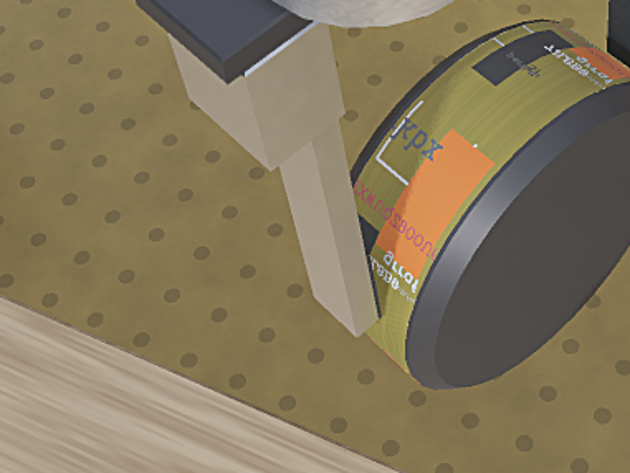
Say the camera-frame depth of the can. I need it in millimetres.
It's 288 millimeters away.

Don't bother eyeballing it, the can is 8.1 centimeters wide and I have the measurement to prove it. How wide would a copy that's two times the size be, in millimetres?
That comes to 162 millimeters.

